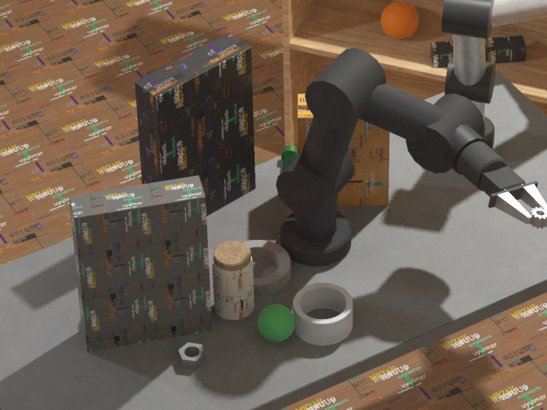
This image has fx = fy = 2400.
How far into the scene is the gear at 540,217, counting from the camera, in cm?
368 centimetres
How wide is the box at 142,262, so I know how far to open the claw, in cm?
21 centimetres
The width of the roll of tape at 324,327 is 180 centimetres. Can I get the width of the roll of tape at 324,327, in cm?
Roughly 9 centimetres. The 180 centimetres figure must have the wrong number or unit.
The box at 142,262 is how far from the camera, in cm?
373 centimetres
